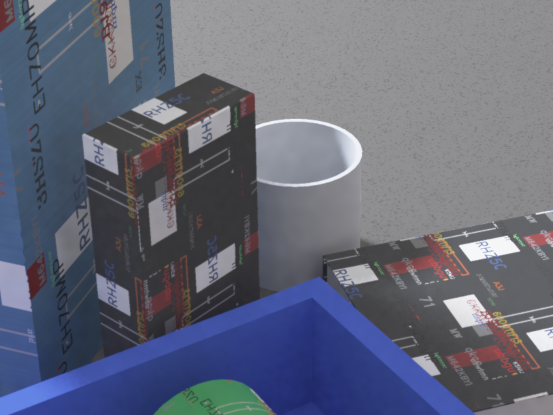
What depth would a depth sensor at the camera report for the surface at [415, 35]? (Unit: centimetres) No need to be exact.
about 119cm
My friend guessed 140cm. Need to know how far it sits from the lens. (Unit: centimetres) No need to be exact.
about 119cm
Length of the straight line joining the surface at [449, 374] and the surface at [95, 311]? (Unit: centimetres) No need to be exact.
about 21cm
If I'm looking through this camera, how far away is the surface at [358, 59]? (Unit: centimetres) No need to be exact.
about 115cm
